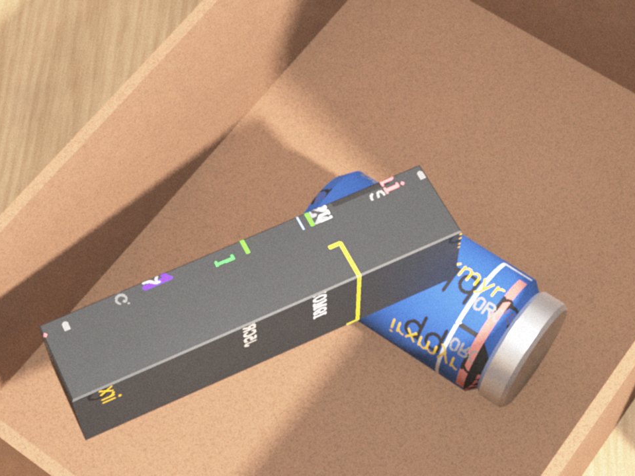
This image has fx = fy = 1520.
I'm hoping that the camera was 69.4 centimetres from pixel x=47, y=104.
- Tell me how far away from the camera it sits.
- approx. 83.5 centimetres
